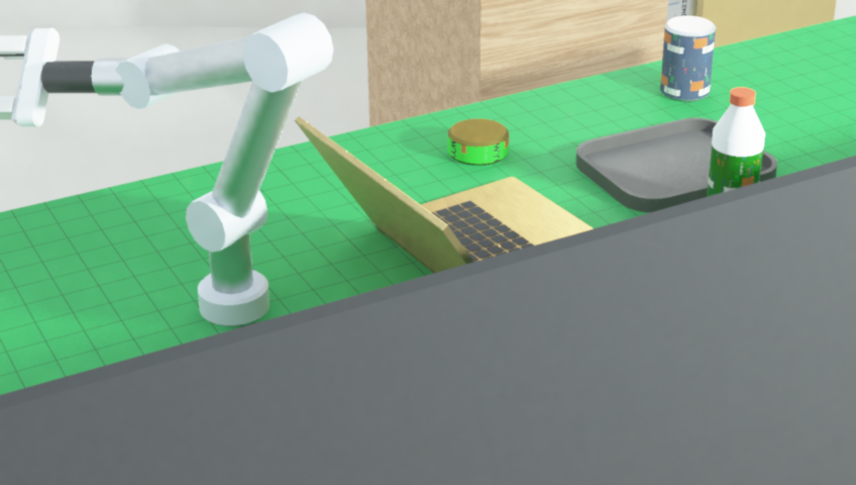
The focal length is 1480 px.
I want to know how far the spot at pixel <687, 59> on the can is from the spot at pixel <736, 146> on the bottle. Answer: Around 1.3 feet, point to point.
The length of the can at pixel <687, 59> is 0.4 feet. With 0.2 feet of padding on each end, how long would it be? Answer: That comes to 0.8 feet.
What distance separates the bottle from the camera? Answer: Depth: 5.8 feet.
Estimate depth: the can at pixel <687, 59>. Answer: The depth is 7 feet.
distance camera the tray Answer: That's 6.5 feet.
